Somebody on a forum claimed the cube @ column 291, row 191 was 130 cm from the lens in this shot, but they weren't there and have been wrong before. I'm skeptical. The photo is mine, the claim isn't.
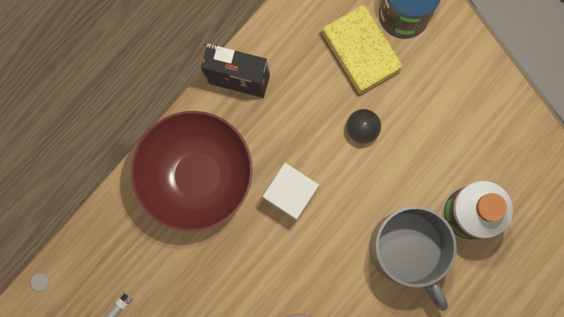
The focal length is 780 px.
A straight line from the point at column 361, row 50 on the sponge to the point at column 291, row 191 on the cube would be 19.5 cm long.
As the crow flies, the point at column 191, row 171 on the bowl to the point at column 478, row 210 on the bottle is 35.1 cm.
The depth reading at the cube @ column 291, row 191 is 92.4 cm.
